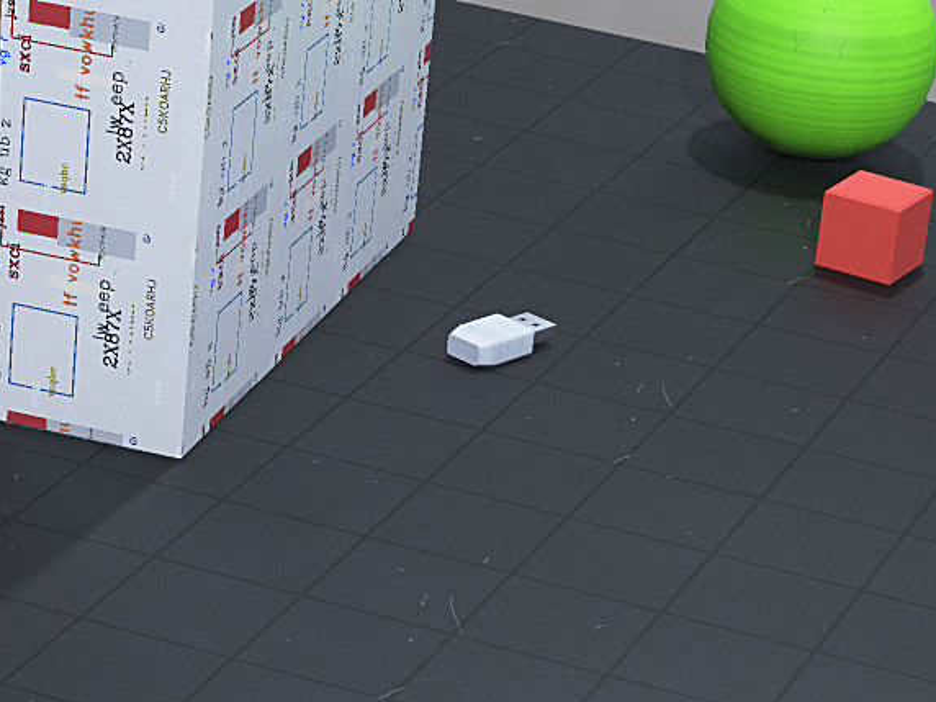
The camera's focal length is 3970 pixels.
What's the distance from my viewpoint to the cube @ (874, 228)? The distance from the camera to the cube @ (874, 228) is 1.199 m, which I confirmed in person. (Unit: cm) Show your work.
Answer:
Depth ≈ 119.9 cm, as given
Answer: 119.9 cm
